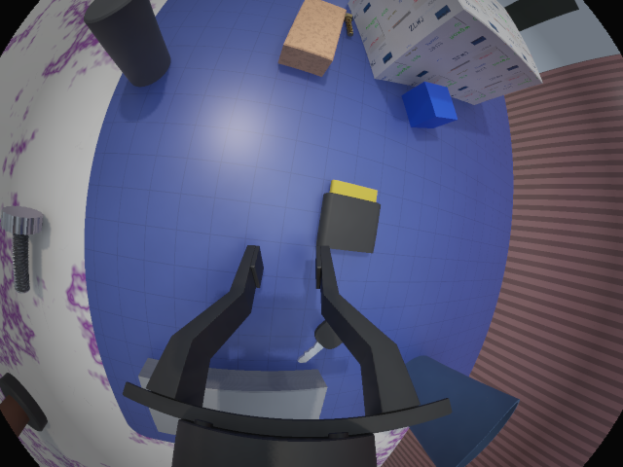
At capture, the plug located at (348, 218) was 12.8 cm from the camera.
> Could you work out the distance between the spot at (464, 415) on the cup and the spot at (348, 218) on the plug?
16.1 cm
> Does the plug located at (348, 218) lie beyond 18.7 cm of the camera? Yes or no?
no
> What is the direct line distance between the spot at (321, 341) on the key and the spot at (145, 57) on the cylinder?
20.6 cm
